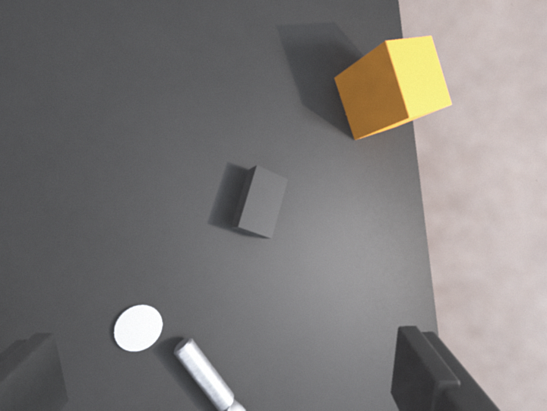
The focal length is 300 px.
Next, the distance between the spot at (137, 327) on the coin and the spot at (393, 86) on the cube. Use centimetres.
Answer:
22.4
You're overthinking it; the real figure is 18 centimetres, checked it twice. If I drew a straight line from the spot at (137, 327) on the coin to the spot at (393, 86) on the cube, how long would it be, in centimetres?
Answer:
18
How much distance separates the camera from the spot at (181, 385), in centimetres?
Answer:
13.9
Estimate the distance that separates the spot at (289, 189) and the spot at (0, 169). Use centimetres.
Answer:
13.2
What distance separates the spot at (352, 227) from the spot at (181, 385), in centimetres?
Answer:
13.2
